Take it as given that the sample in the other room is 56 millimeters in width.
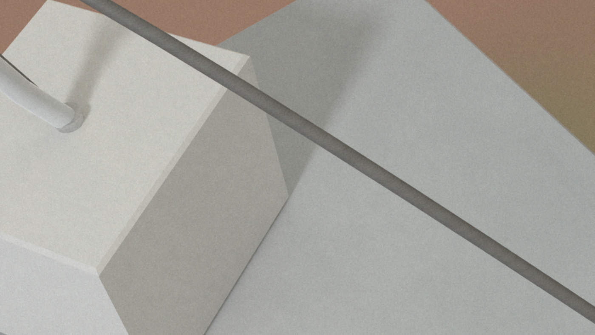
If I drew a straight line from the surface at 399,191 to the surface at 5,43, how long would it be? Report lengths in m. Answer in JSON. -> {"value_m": 1.531}
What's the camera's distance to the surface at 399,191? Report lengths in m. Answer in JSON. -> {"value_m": 0.385}
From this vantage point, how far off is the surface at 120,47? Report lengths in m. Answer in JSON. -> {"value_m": 0.573}
